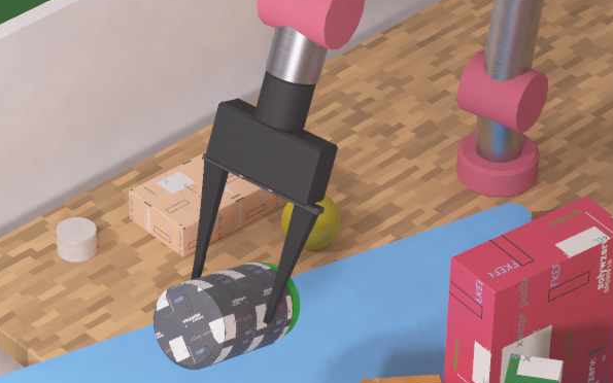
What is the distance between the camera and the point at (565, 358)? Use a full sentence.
Measured from the camera, the point at (565, 358) is 8.8 ft away.
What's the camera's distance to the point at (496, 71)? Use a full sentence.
The range from the camera to the point at (496, 71) is 9.7 ft.
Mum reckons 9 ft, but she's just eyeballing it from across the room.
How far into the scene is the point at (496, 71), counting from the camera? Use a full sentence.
The depth of the point at (496, 71) is 9.7 ft.
